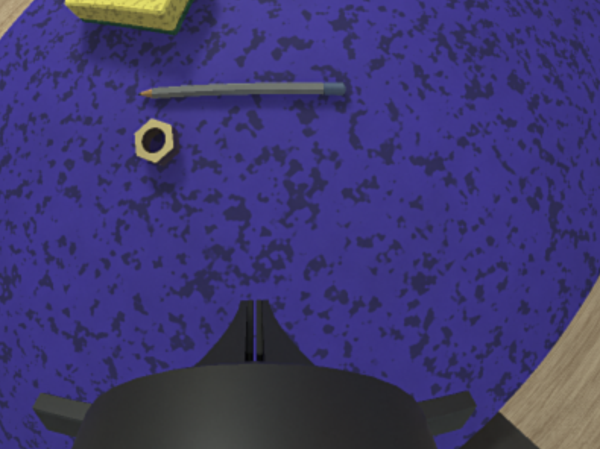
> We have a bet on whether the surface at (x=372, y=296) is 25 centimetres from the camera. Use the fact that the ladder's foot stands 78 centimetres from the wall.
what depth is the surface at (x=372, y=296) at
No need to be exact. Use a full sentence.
The surface at (x=372, y=296) sits 21 centimetres from the camera.
